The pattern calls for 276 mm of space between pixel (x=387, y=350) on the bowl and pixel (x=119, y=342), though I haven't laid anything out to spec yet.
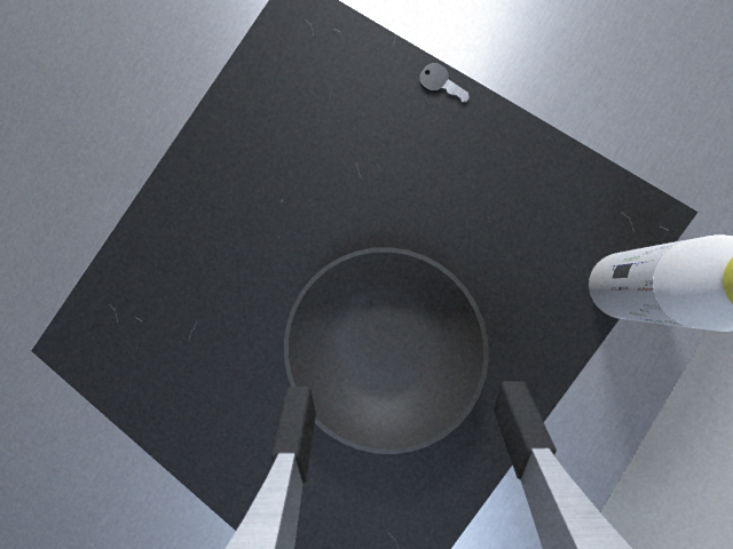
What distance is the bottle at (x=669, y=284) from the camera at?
163 mm
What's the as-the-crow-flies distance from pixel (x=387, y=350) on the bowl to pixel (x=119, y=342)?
216 mm
